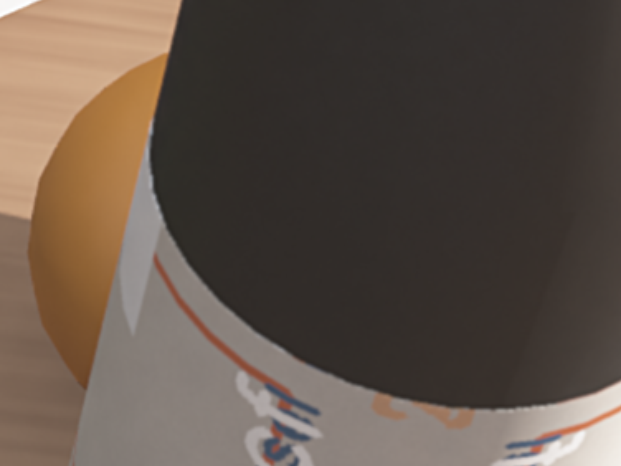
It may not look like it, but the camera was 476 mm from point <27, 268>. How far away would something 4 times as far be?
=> 1904 mm.
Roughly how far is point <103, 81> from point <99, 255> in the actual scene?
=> Around 81 mm.
